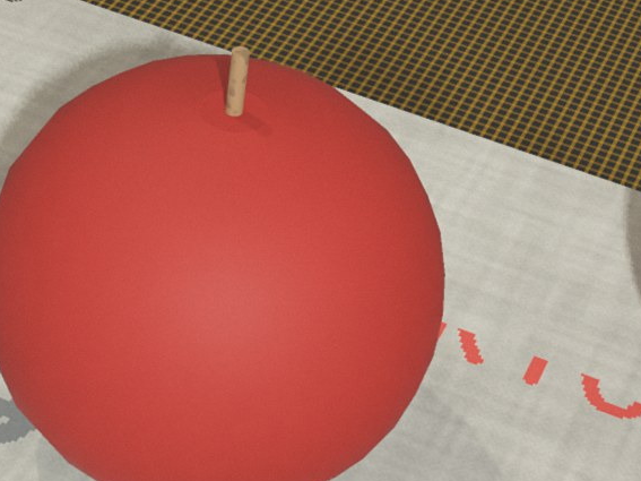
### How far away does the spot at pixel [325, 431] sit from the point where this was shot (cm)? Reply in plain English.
The spot at pixel [325, 431] is at a depth of 26.9 cm.

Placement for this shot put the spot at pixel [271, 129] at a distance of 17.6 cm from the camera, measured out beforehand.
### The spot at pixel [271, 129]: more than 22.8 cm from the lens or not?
No

